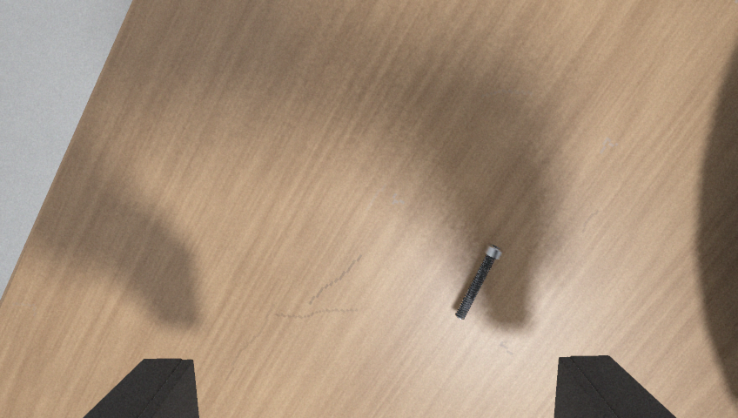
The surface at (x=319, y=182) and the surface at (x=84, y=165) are 2.5 inches apart.
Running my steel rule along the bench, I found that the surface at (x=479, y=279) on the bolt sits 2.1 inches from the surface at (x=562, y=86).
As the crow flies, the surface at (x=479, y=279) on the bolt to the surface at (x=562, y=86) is 2.1 inches.
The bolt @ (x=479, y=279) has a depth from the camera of 4.8 inches.
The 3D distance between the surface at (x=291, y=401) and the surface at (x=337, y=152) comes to 2.9 inches.
